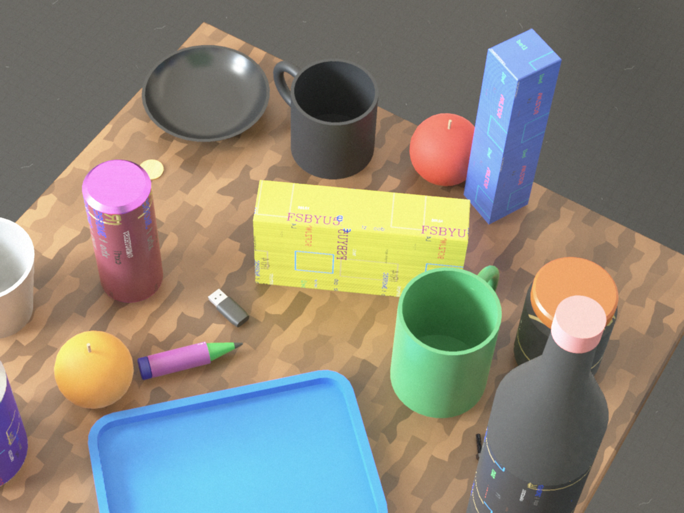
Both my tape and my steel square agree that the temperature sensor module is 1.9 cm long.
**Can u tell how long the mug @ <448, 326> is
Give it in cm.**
~12.4 cm

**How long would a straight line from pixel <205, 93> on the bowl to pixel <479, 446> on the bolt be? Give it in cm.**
~43.3 cm

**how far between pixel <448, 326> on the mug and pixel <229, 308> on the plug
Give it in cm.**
~18.3 cm

